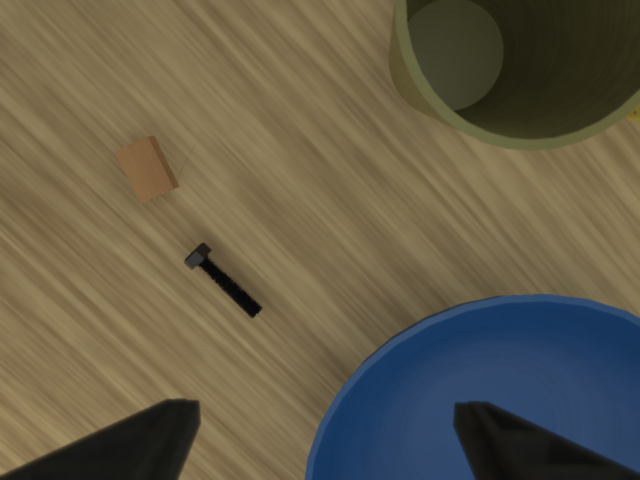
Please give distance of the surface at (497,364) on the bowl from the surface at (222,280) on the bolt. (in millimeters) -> ~144 millimetres
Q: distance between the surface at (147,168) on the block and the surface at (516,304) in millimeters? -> ~174 millimetres
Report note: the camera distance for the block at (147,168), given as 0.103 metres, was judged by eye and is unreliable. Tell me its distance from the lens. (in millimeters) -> ~225 millimetres
